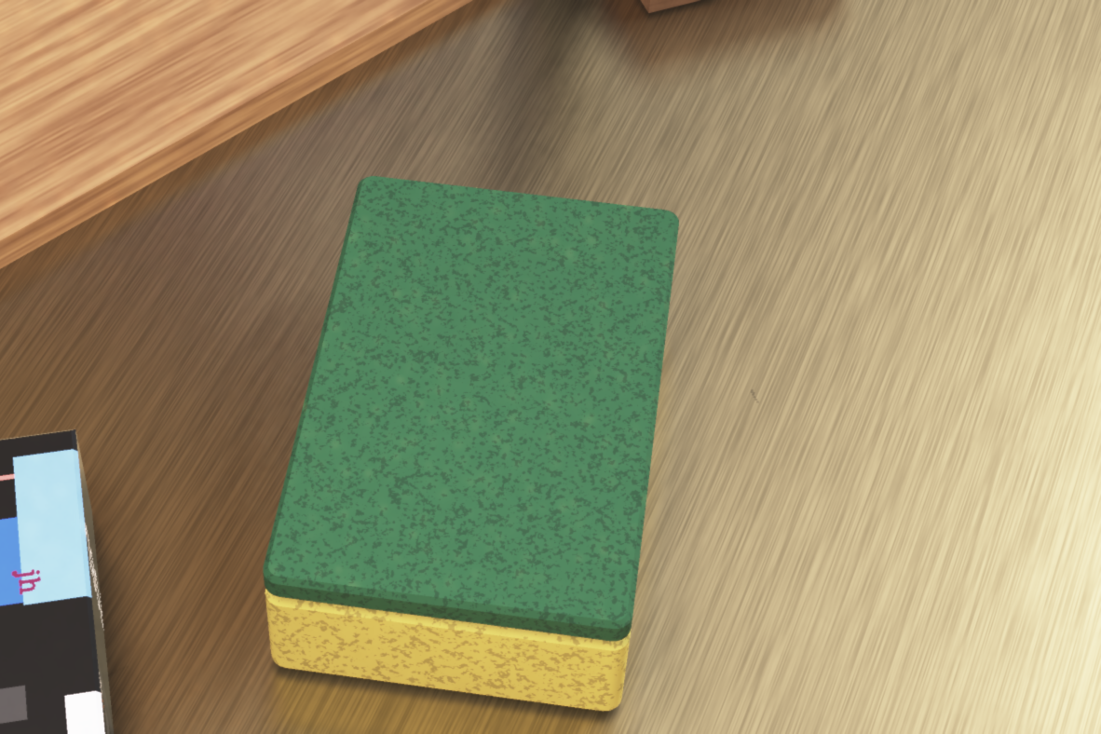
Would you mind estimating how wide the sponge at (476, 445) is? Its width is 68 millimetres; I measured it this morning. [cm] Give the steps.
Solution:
Real size ≈ 6.8 cm (your figure)
So the width is 6.8 cm.
